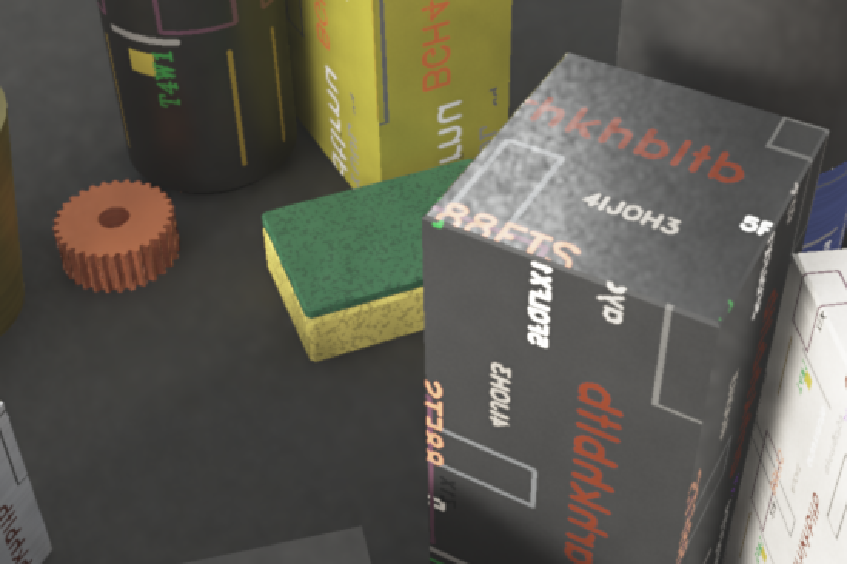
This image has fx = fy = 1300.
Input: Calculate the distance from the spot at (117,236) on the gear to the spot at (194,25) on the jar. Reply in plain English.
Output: Straight line: 94mm.
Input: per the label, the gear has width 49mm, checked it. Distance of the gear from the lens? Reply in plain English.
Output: 545mm.
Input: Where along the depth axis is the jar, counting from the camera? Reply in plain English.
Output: Depth: 533mm.
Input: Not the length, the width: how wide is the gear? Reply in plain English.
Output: 49mm, as you mentioned.
